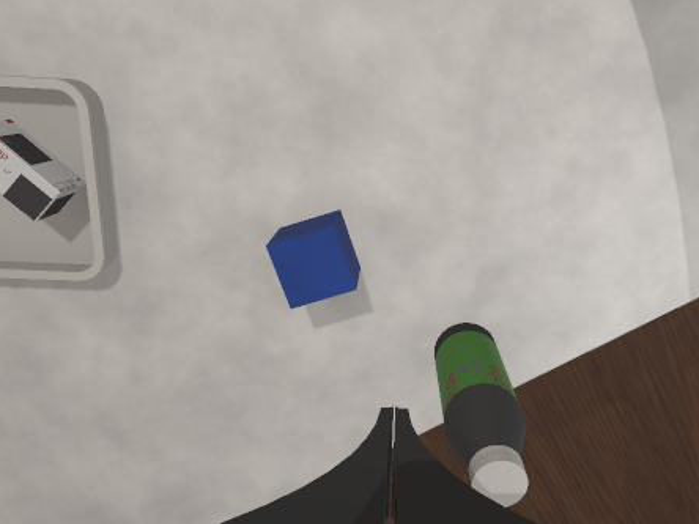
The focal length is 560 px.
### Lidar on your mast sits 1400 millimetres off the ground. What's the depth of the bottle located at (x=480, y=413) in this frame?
319 millimetres.

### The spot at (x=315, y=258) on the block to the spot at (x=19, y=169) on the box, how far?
195 millimetres.

